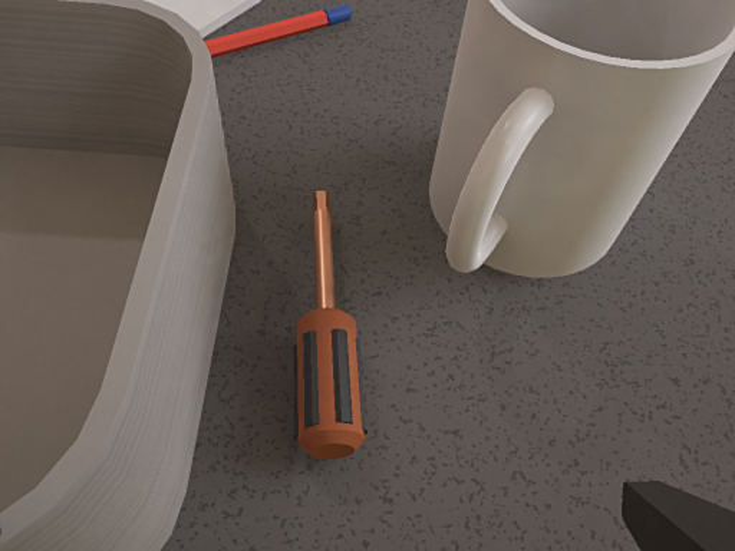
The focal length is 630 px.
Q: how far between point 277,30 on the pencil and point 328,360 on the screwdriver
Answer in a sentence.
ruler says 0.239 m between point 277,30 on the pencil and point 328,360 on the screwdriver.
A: As the crow flies, point 277,30 on the pencil to point 328,360 on the screwdriver is 0.239 m.
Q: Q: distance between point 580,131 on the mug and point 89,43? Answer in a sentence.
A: Going straight from point 580,131 on the mug to point 89,43 covers 0.208 m.
